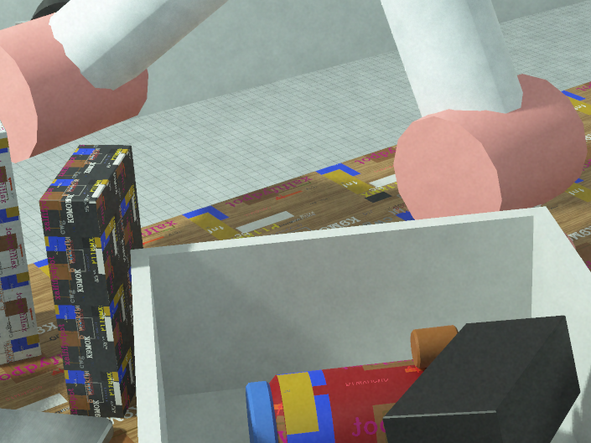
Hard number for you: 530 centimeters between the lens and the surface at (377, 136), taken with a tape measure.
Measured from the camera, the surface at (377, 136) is 530 centimeters away.
